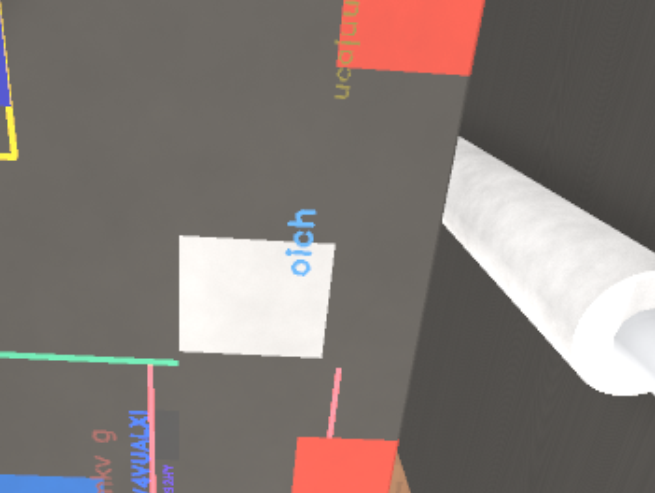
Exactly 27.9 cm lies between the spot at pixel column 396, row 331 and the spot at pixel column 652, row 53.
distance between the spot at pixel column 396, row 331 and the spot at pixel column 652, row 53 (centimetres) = 27.9
